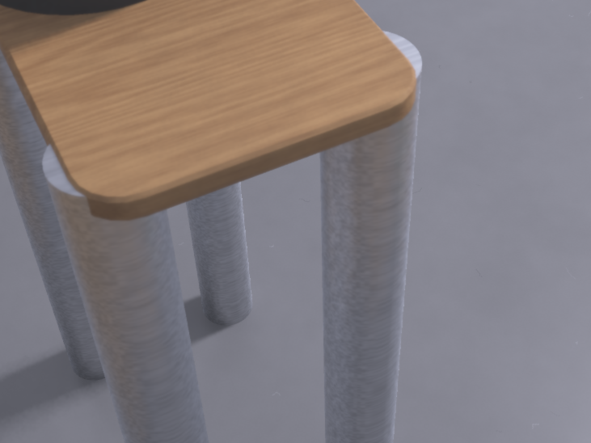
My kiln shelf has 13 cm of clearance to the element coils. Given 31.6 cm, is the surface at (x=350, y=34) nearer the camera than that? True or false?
true

